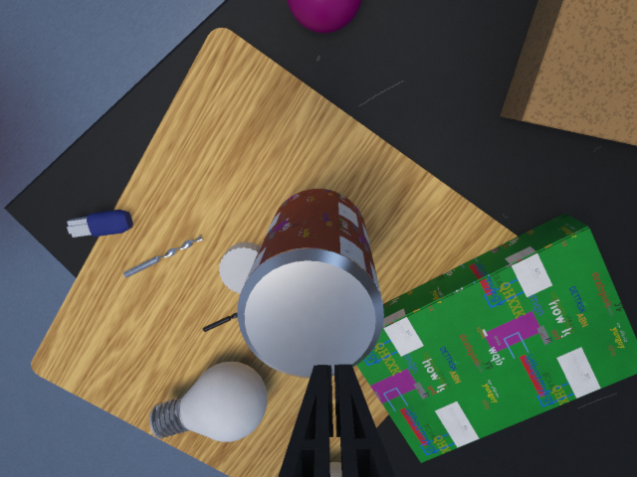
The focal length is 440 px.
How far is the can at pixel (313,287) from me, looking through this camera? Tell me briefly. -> About 0.19 m.
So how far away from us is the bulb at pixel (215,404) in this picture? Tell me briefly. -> The bulb at pixel (215,404) sits about 0.3 m away.
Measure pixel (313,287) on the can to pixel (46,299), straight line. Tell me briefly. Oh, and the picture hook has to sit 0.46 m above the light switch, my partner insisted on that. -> Straight line: 1.42 m.
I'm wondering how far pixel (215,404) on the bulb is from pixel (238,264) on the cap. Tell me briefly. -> It's about 0.1 m.
